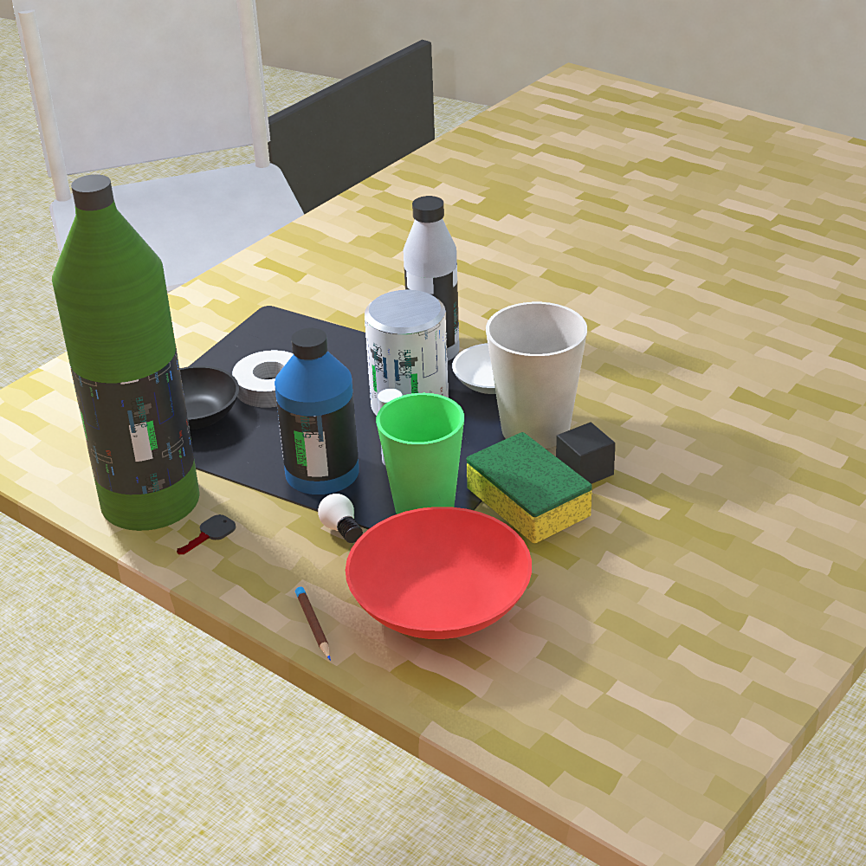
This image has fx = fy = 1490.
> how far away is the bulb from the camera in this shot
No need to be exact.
~1.3 meters.
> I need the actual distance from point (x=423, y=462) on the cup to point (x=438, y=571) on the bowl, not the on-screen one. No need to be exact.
~0.1 meters.
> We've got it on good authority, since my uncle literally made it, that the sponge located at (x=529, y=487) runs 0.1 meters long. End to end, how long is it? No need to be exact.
0.1 meters.
